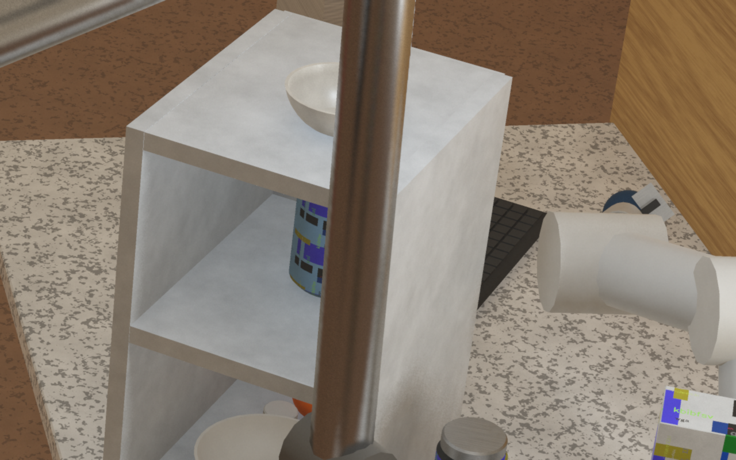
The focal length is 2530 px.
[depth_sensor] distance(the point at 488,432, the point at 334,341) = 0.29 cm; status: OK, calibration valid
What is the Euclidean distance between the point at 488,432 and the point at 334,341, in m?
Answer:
About 0.29 m, going by the photo. Is 0.29 cm a typo?
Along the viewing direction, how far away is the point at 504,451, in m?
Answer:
I'd say 2.31 m.
